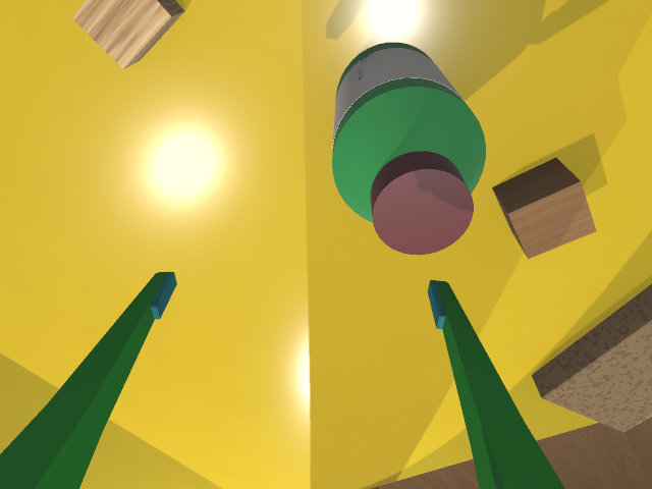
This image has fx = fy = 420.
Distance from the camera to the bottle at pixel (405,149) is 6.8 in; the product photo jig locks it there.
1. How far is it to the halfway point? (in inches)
3.4 in.
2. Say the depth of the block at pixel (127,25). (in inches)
About 9.8 in.
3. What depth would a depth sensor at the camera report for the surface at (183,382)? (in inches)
About 19 in.
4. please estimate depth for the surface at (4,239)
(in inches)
About 14.8 in.
